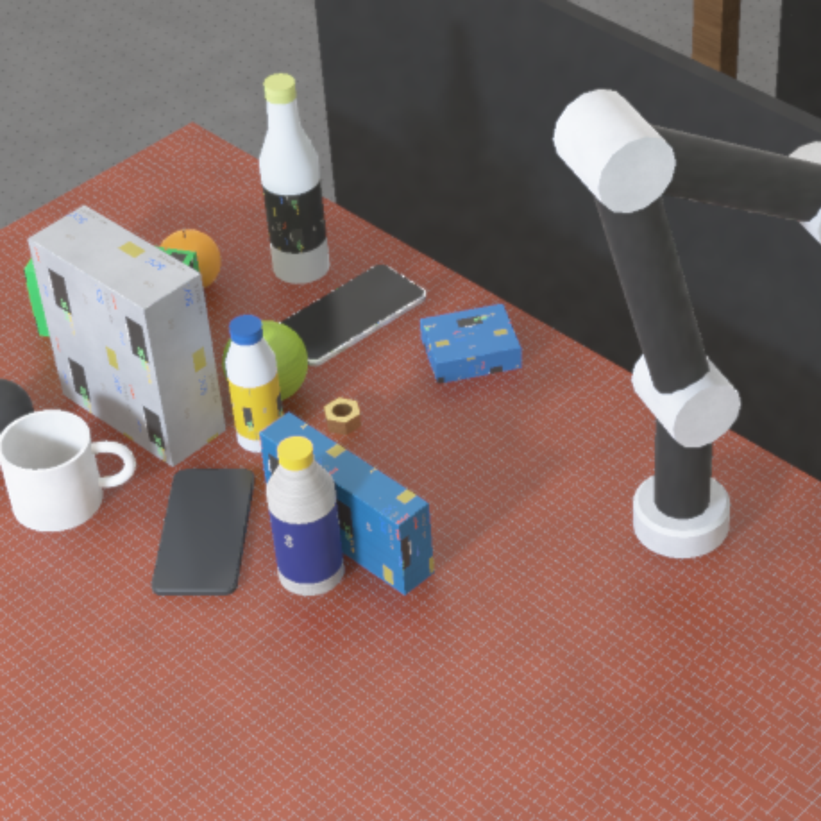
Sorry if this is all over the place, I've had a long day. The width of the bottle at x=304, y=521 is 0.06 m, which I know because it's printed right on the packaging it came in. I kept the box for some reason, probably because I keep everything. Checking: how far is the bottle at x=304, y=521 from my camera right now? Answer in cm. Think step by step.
Real size = 6.0 cm (given)
Edges: (270, 520), (337, 511)
Size in pixels = √((337 − 270)² + (520 − 511)²) = 68 px
Focal length ≈ 2130 px
Depth = focal length × real size ÷ size in pixels = 2130 × 6.0 ÷ 68 = 187.9 cm
